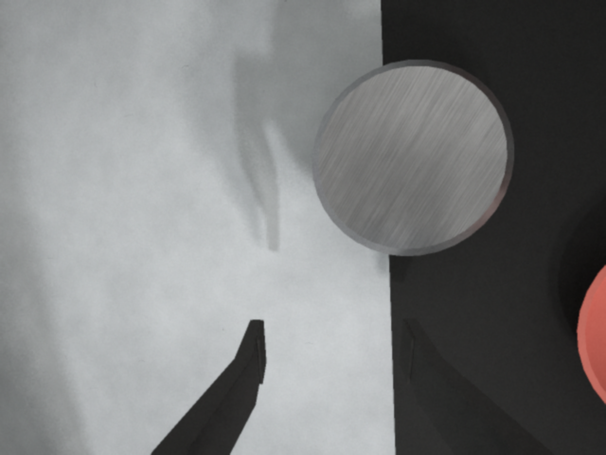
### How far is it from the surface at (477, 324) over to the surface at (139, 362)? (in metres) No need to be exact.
0.22 meters.

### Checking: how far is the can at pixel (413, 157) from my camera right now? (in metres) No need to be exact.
0.14 meters.

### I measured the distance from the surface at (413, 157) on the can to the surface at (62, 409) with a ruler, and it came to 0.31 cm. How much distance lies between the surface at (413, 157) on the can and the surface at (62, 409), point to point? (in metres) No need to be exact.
That 0.31 cm doesn't fit this picture. I'd estimate 0.31 meters.

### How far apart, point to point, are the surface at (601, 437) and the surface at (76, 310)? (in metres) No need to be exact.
0.33 meters.

